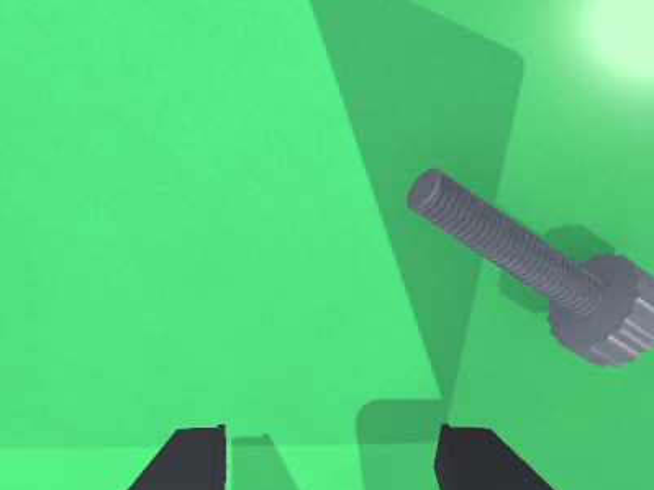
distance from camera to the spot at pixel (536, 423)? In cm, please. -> 11.7 centimetres
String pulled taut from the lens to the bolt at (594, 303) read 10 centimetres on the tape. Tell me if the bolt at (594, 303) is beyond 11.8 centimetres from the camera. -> No
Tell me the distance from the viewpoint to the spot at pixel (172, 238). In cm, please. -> 10.1 centimetres
